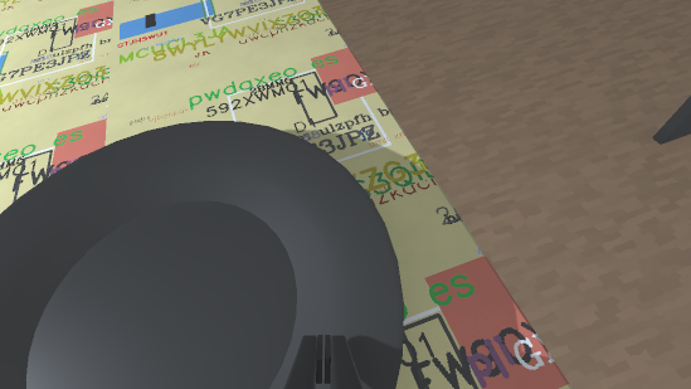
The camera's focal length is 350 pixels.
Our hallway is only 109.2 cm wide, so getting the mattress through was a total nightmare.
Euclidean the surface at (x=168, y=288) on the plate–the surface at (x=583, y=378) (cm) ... 115.6
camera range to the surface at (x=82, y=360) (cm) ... 15.6
